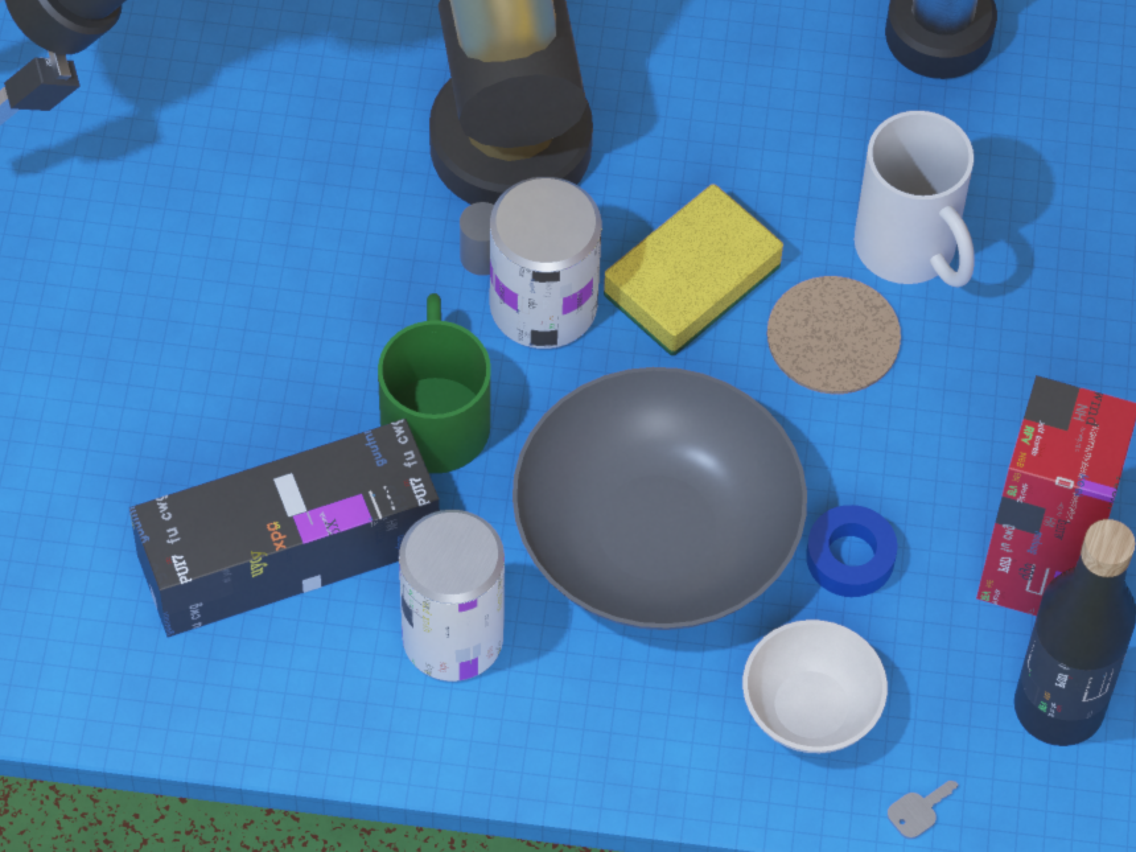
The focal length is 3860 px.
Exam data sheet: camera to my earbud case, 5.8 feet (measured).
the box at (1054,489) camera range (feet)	8
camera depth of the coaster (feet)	9
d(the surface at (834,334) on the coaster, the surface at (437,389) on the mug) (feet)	1
